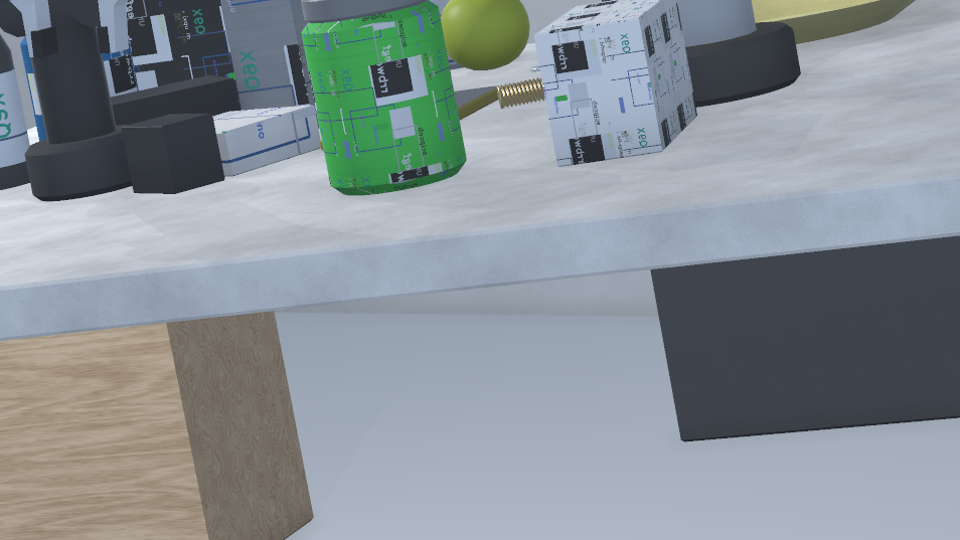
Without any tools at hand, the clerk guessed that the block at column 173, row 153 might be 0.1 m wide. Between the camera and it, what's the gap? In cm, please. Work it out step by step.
Actual size ≈ 6.0 cm
Edges: (127, 162), (217, 145)
Apparent size = √((217 - 127)² + (162 - 145)²) = 92 px
Focal length ≈ 3450 px
Depth = focal length × actual size / apparent size = 3450 × 6.0 / 92 = 225.0 cm
